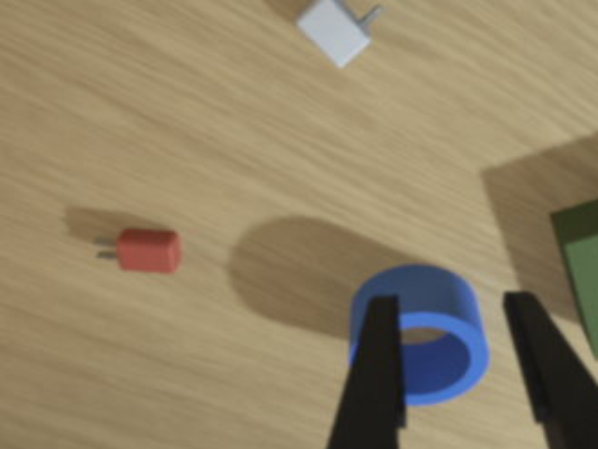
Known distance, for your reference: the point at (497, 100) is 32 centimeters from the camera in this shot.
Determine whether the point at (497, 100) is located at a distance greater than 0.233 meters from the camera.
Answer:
yes
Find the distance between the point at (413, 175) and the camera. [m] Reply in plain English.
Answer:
It's 0.361 meters away.
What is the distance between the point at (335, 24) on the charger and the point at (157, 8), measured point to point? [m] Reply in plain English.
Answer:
I get 0.104 meters.
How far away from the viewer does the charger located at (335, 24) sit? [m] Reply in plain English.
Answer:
The camera is 0.282 meters from the charger located at (335, 24).
